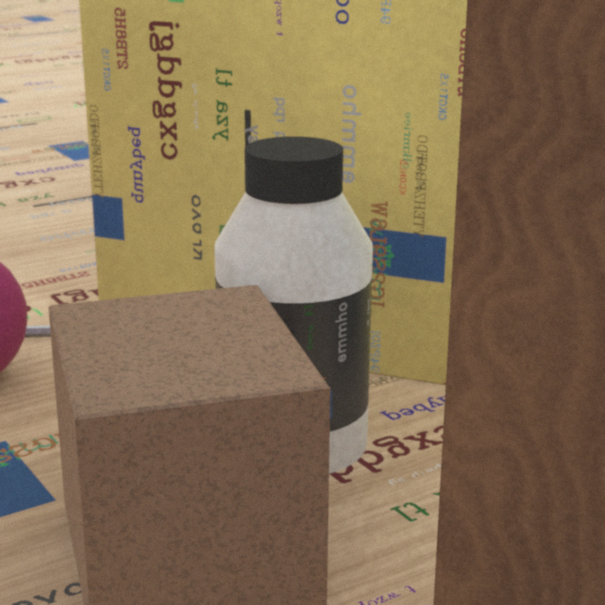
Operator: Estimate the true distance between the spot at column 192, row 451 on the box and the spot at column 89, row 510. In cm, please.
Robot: Approximately 2.8 cm.
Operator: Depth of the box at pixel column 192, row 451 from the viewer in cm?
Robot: Approximately 27.7 cm.
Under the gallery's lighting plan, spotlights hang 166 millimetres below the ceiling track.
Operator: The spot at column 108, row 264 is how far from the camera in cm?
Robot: Approximately 46.4 cm.
